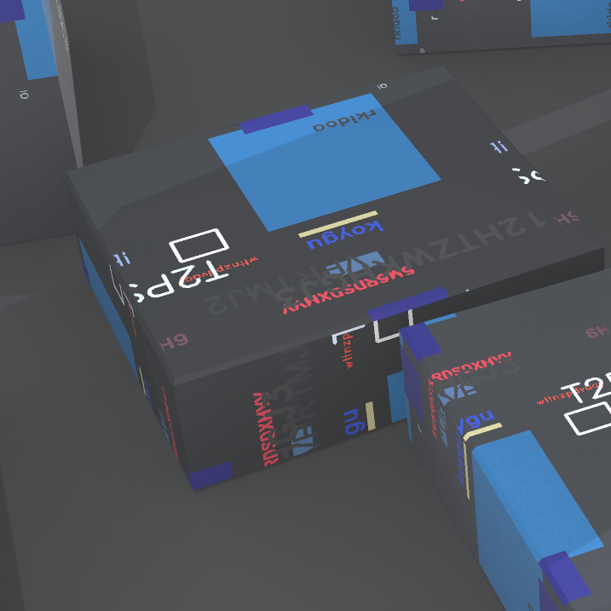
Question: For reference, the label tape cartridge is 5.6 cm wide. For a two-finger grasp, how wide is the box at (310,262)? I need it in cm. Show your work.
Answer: Depth ≈ 36.2 cm
Opposite edges: (115, 336), (549, 187)
Size in the image = √((549 - 115)² + (336 - 187)²) = 459 px
Focal length ≈ 1880 px
Actual size = depth × size in the image / focal length = 36.2 × 459 / 1880 = 8.8 cm
